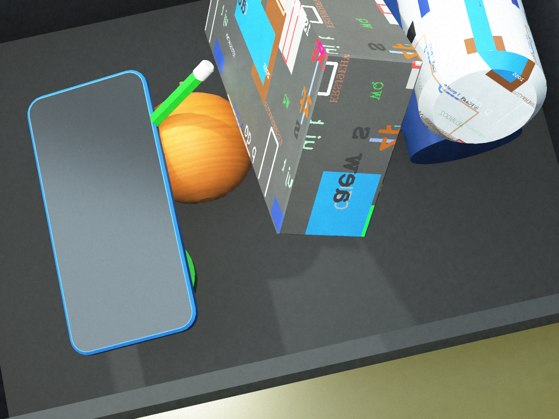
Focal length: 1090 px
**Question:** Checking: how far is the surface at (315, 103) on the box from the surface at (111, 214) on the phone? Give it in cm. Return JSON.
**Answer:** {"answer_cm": 20}

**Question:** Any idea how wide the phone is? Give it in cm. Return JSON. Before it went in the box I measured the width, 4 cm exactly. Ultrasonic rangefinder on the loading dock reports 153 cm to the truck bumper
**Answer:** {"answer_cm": 4}

